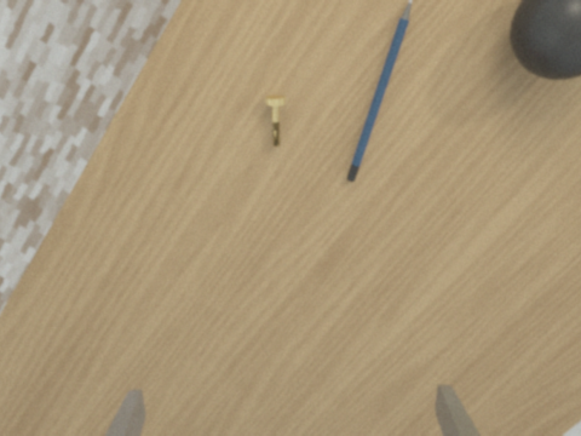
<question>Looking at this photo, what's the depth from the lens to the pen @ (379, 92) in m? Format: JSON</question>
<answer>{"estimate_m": 0.39}</answer>
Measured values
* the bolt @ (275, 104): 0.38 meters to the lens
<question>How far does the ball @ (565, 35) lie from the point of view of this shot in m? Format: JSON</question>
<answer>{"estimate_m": 0.32}</answer>
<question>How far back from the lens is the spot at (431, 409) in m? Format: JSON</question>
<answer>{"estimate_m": 0.53}</answer>
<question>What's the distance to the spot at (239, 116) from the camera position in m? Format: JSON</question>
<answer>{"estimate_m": 0.4}</answer>
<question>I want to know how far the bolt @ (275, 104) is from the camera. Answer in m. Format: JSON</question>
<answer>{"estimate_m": 0.38}</answer>
